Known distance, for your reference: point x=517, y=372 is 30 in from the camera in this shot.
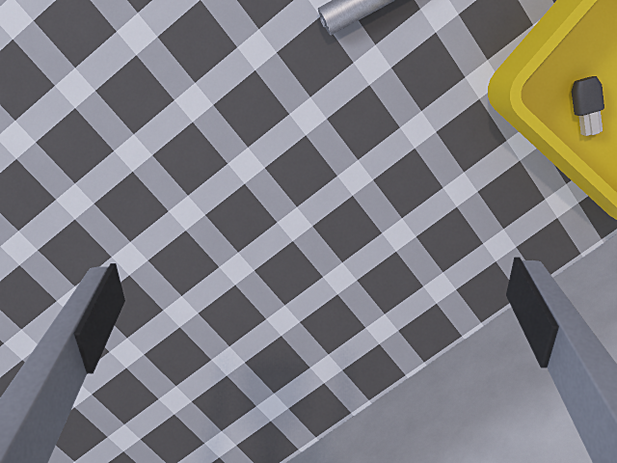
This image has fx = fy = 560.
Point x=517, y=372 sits 30 in from the camera.
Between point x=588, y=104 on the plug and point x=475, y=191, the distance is 3.7 in.
